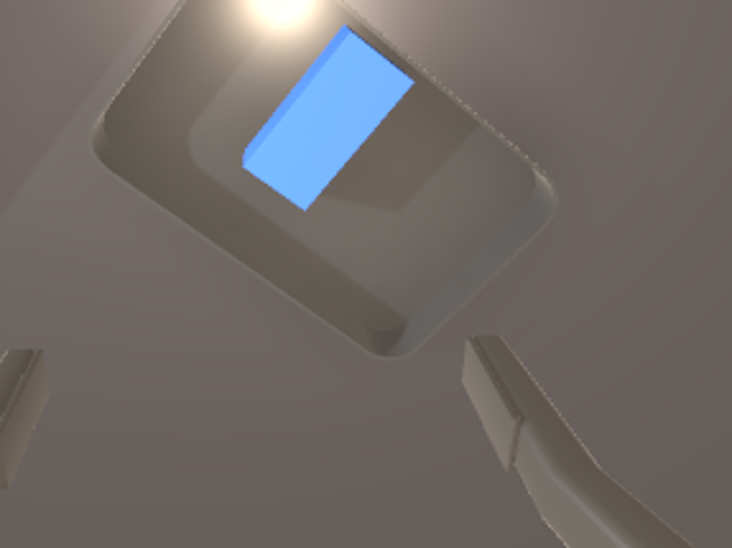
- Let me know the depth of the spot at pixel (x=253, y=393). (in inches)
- 16.1 inches
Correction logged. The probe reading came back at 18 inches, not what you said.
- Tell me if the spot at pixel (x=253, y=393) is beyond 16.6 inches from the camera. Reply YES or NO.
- YES
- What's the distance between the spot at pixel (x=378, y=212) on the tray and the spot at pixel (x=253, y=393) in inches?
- 6.1 inches
